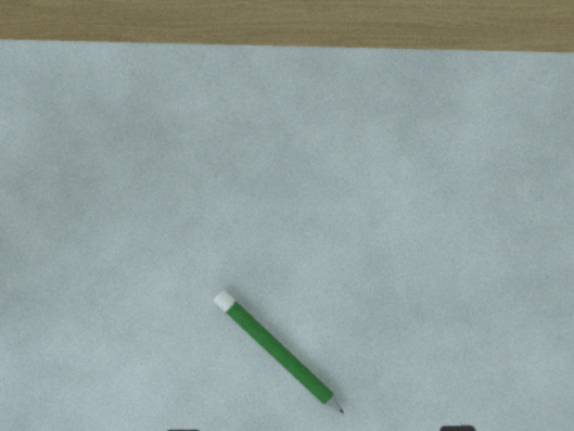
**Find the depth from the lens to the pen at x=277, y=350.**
42.3cm

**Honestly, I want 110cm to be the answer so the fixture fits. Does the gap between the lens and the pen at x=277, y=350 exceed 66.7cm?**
No

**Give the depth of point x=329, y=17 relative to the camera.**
128.7cm

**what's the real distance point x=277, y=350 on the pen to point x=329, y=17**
98cm

